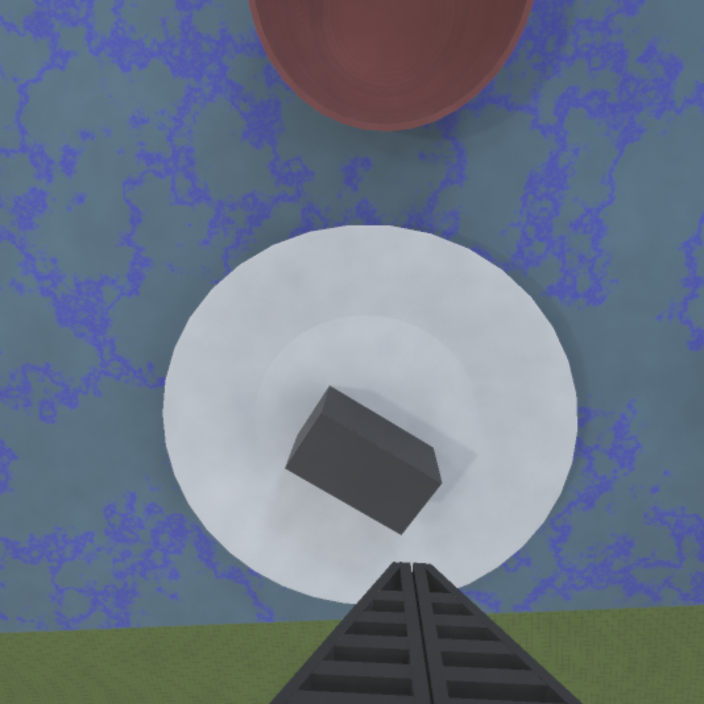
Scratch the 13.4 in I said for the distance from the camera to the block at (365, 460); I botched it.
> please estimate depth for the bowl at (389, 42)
9.5 in
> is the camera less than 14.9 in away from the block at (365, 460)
yes
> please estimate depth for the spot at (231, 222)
10.9 in
